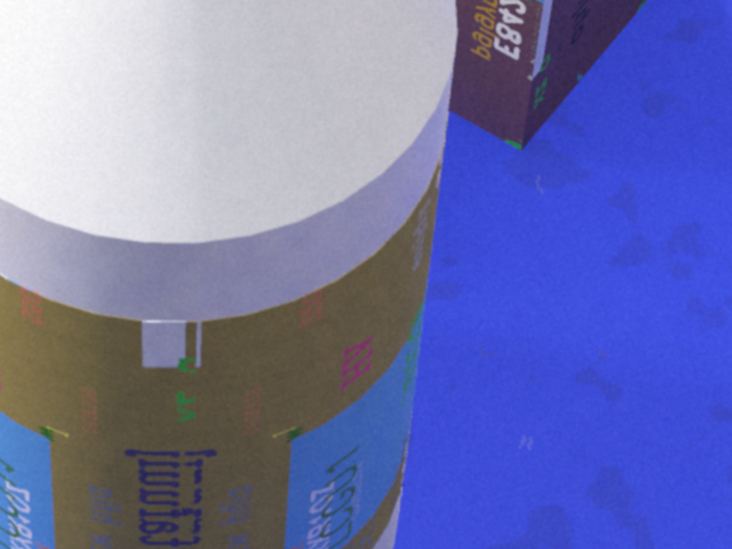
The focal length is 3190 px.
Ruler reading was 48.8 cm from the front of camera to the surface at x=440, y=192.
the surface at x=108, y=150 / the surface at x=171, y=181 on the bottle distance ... 0.8 cm
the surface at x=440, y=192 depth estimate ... 48.8 cm
